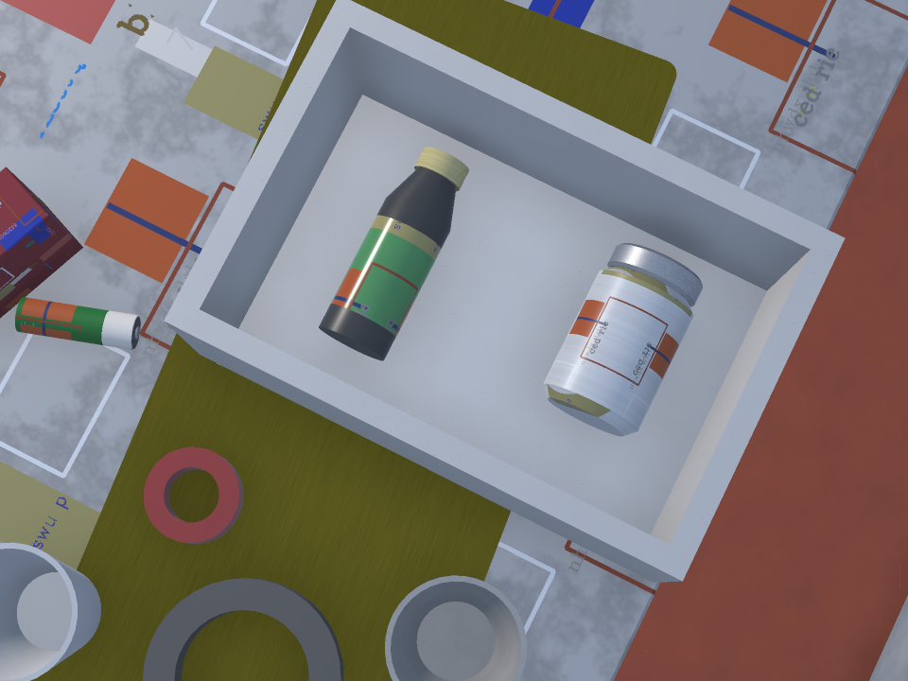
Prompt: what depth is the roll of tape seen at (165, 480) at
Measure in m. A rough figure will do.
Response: 0.92

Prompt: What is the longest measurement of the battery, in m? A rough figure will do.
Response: 0.07

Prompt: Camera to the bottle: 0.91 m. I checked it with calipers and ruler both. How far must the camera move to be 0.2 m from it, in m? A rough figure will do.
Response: 0.71

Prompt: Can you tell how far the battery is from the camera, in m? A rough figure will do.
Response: 0.93

